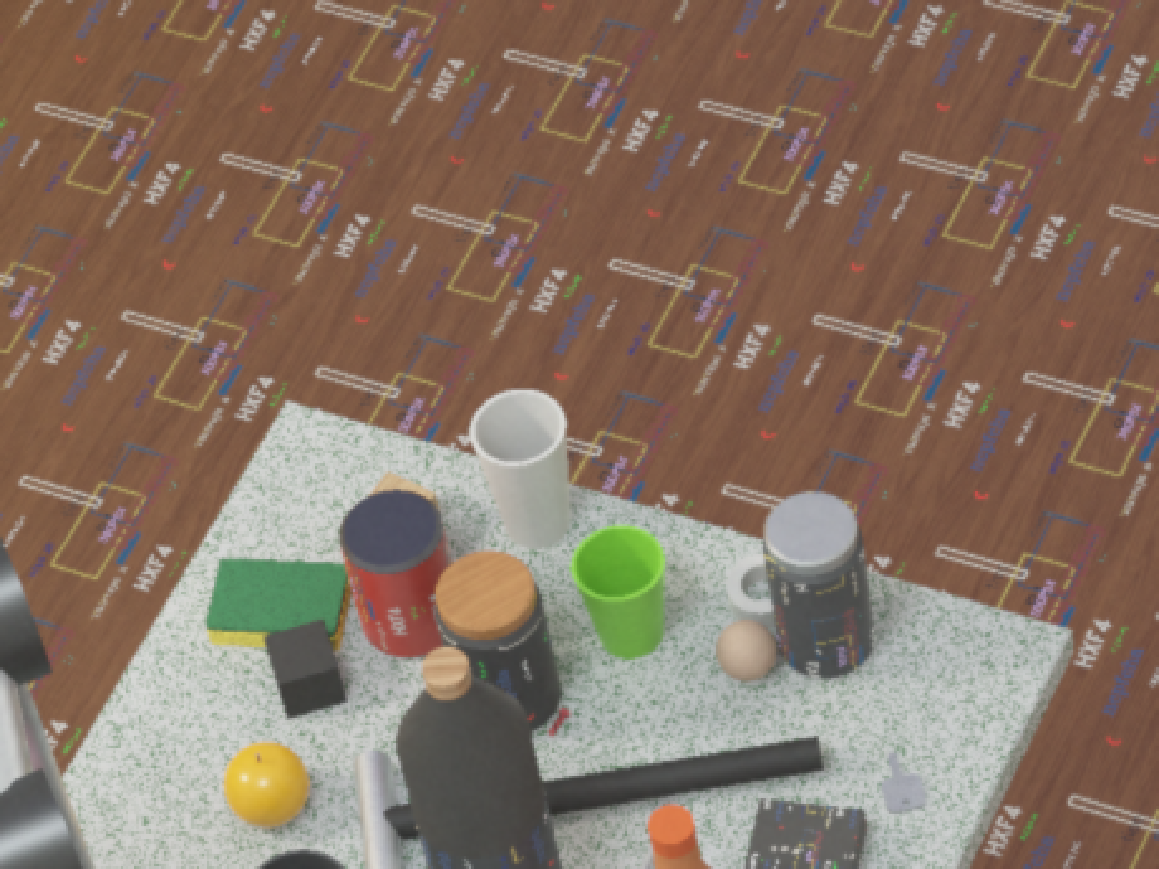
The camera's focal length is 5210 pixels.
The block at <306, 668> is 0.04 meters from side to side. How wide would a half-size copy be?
0.02 meters.
